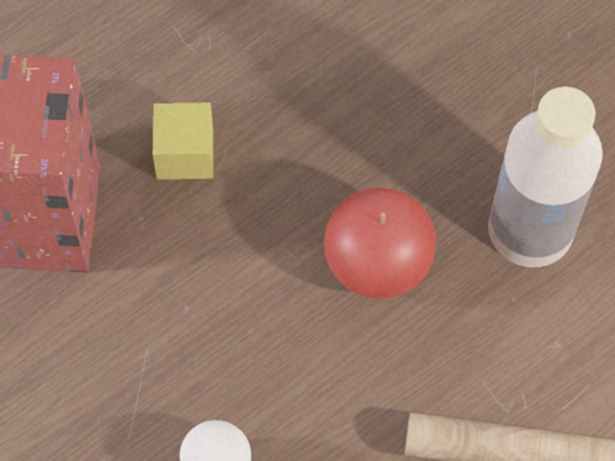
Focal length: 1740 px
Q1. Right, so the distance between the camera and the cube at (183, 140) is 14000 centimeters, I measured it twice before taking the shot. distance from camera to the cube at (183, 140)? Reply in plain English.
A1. That 14000 centimeters doesn't fit this picture. I'd estimate 104.2 centimeters.

